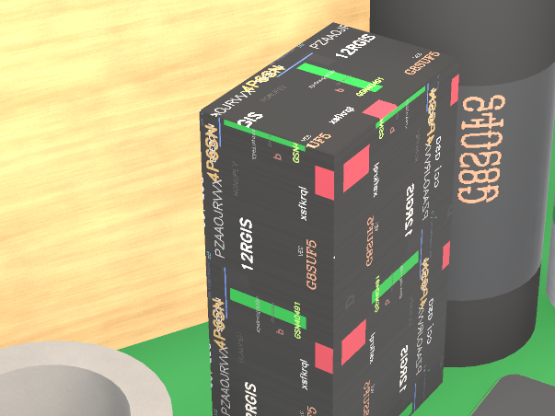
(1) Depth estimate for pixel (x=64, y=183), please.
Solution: I'd estimate 73.2 cm.
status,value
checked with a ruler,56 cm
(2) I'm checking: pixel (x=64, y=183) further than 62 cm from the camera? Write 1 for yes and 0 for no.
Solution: 0
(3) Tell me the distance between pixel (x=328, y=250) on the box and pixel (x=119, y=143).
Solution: It comes to 11.3 cm.
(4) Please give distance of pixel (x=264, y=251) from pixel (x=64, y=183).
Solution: Straight line: 9.6 cm.
